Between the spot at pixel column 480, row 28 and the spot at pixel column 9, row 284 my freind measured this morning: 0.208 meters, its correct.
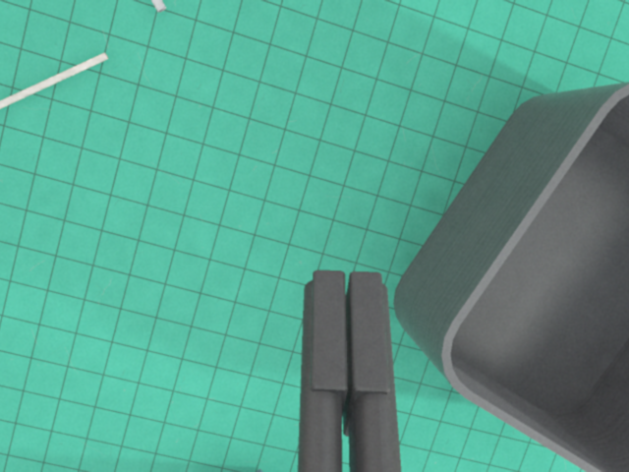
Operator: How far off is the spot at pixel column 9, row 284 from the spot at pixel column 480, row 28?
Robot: 0.208 meters
